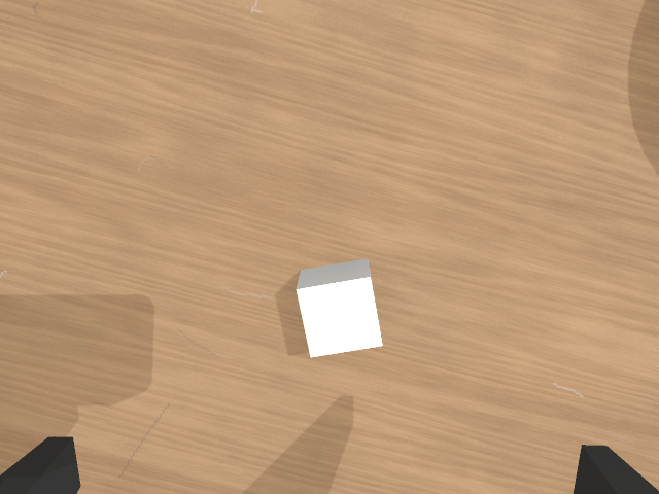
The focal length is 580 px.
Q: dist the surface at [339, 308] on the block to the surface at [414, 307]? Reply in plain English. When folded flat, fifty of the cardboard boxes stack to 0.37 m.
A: Roughly 0.037 m.
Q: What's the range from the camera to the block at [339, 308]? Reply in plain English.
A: 0.184 m.
